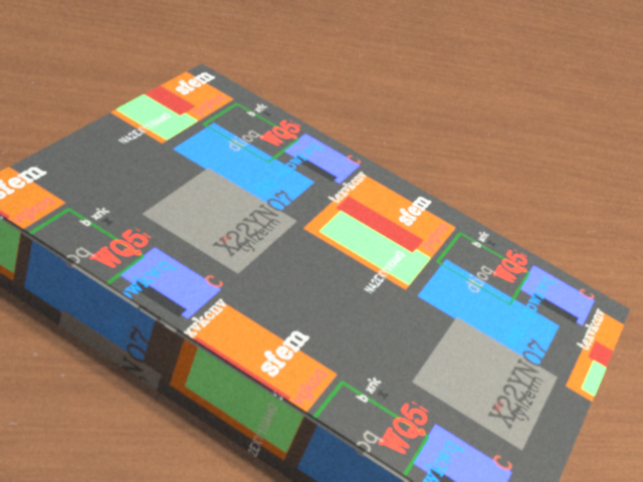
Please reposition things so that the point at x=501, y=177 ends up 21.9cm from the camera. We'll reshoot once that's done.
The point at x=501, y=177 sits 46.9cm from the camera.
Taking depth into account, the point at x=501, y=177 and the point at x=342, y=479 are 22.8cm apart.
